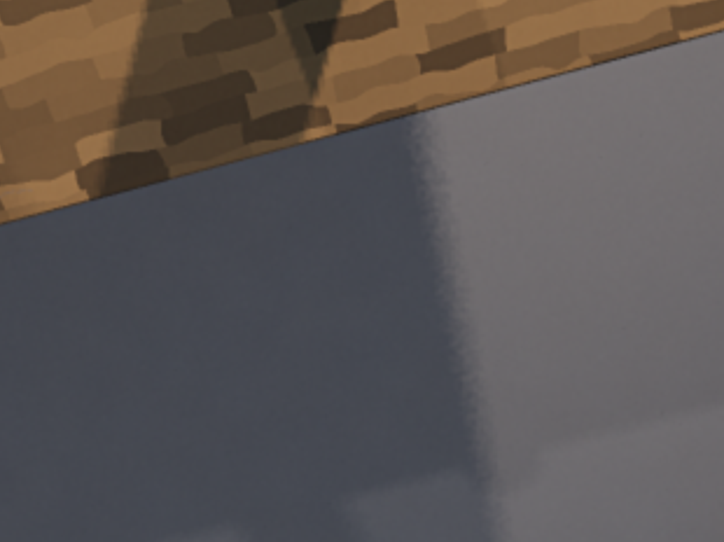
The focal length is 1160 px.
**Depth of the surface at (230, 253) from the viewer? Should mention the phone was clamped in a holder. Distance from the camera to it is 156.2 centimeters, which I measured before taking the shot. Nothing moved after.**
Depth: 156.2 centimeters.

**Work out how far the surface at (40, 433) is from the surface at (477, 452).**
It comes to 66.1 centimeters.

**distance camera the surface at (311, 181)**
152.9 centimeters.

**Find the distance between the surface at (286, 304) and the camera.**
Depth: 161.5 centimeters.

